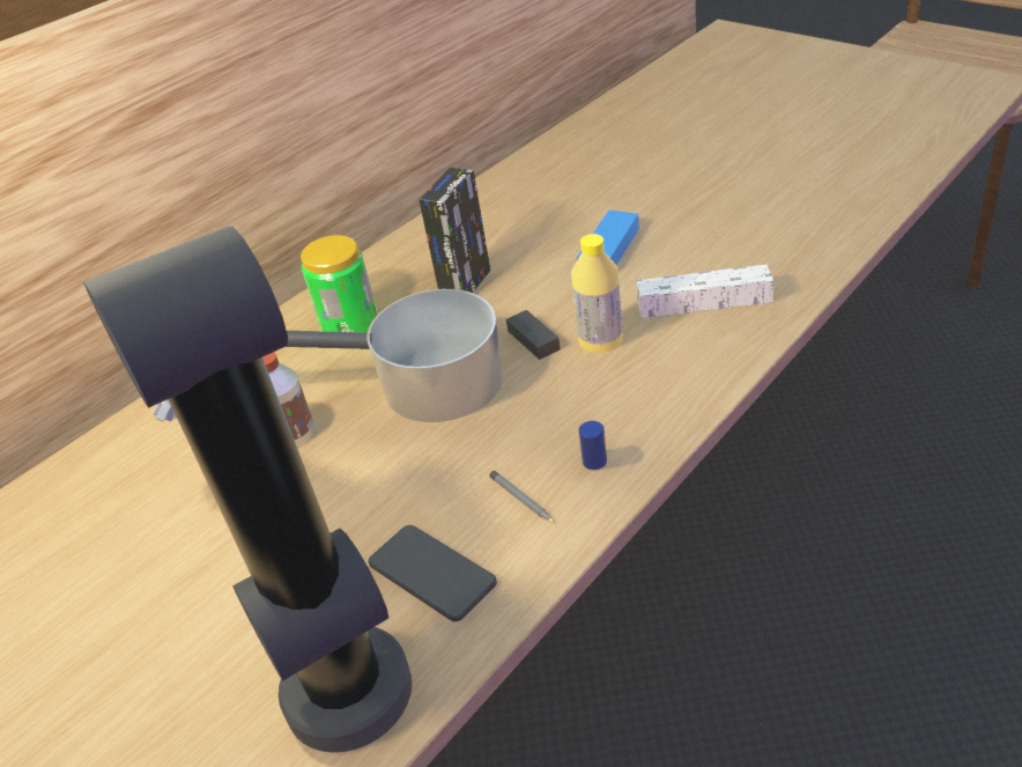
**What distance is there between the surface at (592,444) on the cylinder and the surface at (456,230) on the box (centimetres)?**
43.1

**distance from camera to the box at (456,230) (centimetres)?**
144.2

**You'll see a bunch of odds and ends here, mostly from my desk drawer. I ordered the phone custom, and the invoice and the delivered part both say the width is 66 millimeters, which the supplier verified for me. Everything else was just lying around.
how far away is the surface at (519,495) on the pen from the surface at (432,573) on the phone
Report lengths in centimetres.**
14.2

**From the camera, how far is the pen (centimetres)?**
118.6

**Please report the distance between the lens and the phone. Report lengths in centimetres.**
110.9

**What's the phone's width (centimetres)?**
6.6

